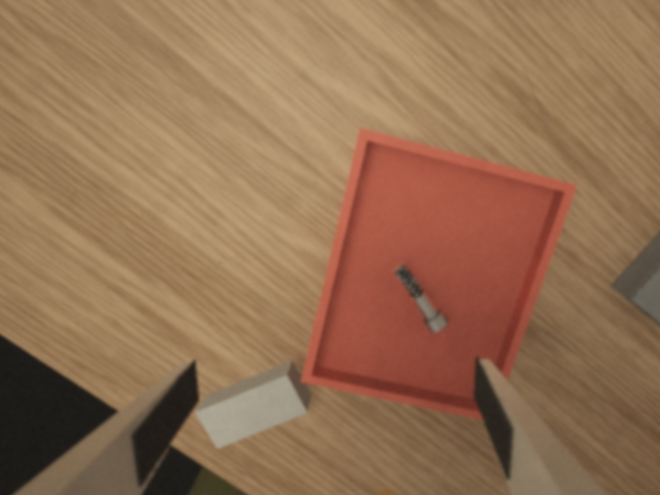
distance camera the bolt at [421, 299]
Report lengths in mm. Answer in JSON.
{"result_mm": 239}
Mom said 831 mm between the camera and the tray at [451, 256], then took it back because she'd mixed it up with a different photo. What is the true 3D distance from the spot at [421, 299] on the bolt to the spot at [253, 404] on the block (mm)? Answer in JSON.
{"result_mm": 111}
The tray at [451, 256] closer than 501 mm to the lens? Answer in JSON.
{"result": true}
